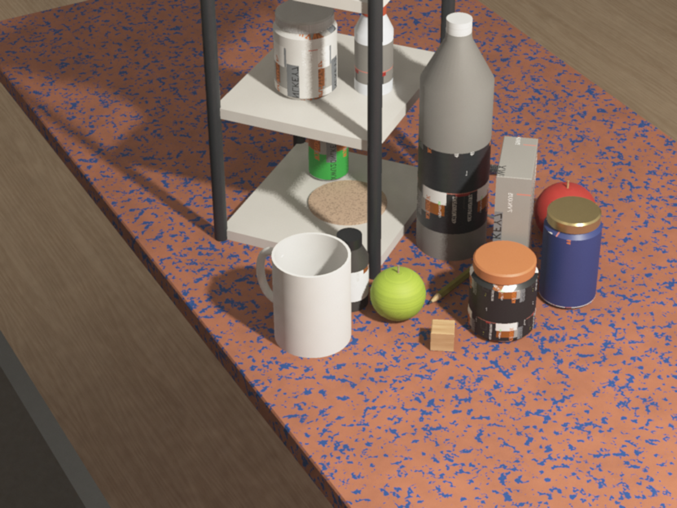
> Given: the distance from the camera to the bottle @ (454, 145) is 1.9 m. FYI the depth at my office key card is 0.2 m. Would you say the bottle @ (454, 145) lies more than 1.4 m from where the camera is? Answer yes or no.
yes
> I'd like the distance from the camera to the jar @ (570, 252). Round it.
approximately 1.9 m
